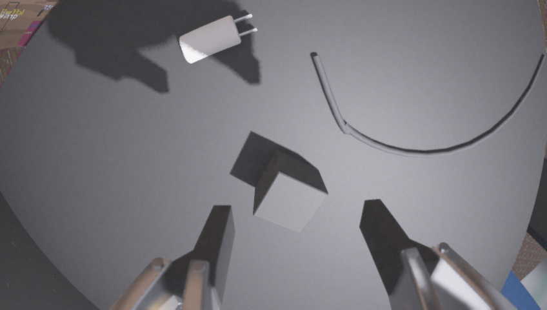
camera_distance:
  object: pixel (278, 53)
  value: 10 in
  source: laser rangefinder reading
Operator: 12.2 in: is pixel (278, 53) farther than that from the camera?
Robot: No.
